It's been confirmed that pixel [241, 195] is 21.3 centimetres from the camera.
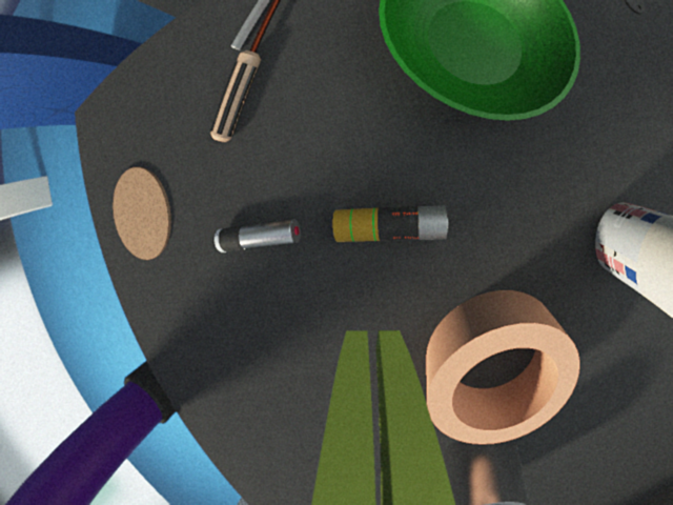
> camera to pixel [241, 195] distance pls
21.3 centimetres.
